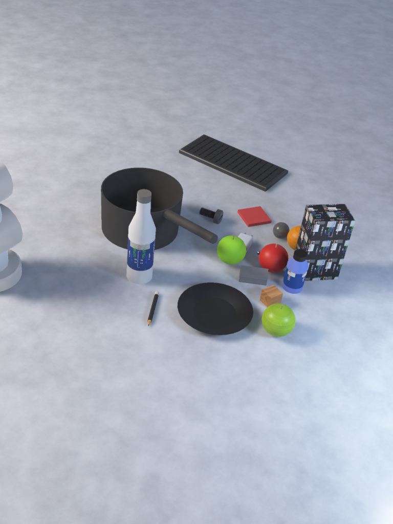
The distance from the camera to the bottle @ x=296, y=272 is 1.6 metres.
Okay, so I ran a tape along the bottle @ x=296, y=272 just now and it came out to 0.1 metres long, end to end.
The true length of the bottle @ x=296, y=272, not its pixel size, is 0.1 metres.
